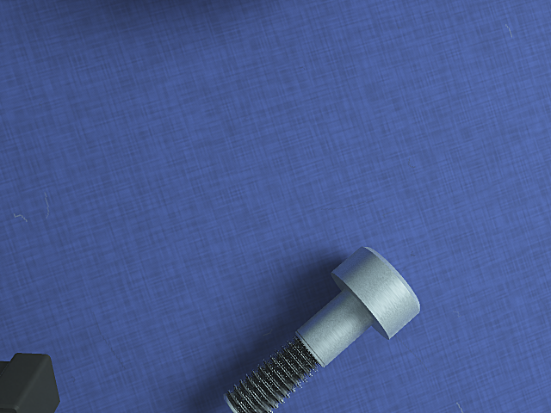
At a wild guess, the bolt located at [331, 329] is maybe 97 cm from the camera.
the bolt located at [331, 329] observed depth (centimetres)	24.8
